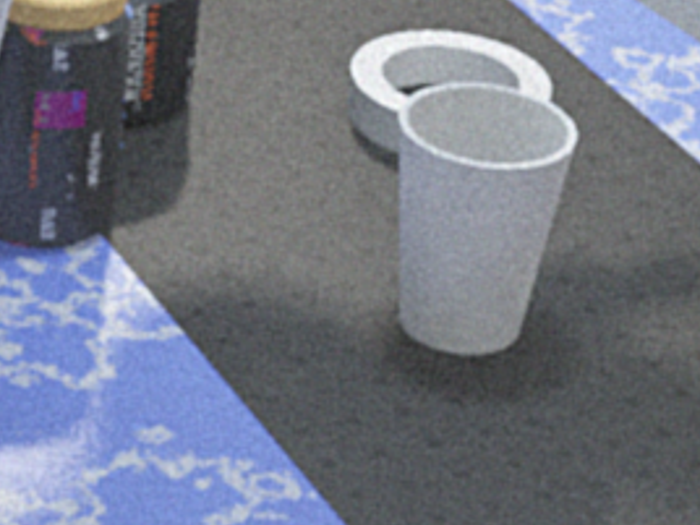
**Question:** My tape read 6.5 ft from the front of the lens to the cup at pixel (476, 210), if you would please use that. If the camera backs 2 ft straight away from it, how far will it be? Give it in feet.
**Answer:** 8.5 ft

